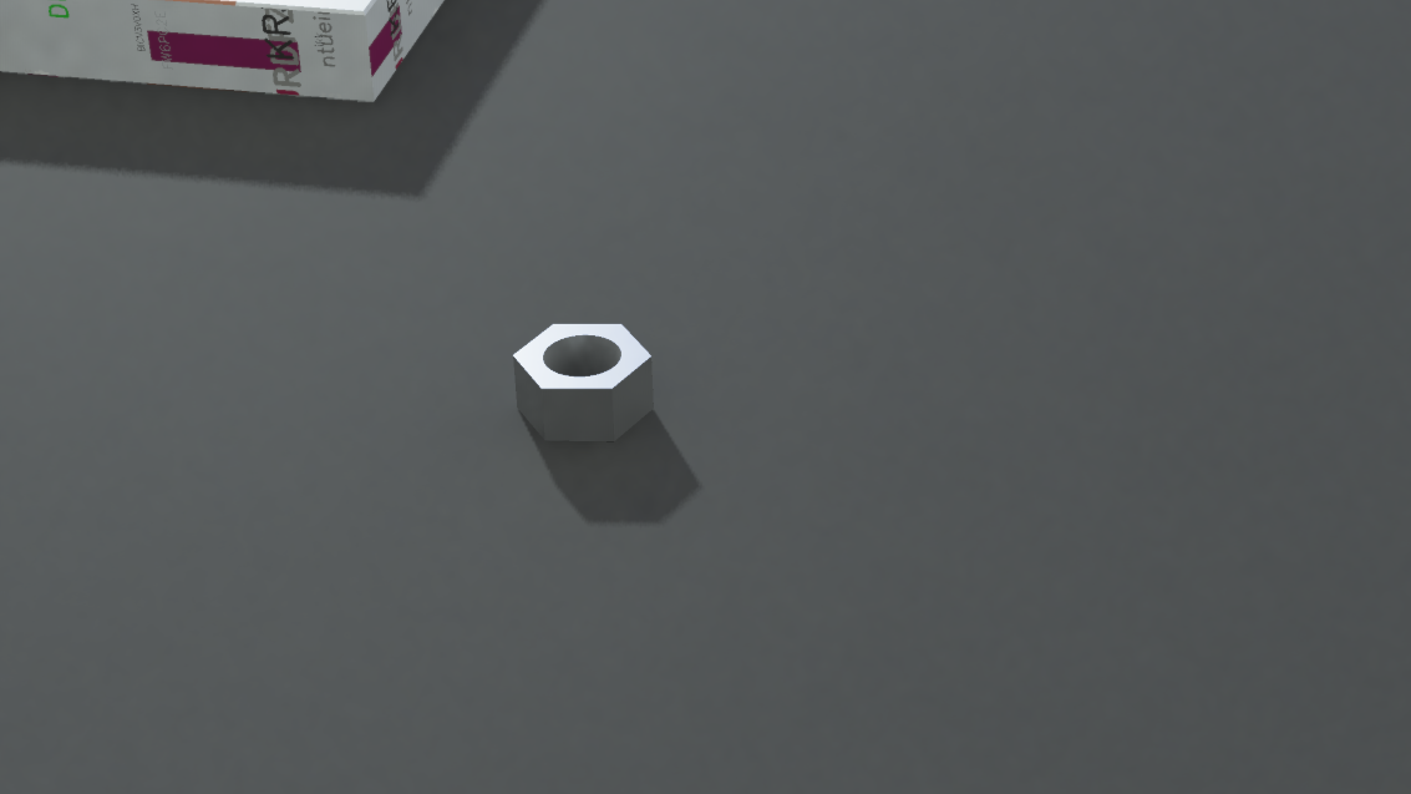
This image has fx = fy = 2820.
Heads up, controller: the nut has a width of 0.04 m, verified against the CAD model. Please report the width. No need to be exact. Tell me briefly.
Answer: Based on your figure, 0.04 m.
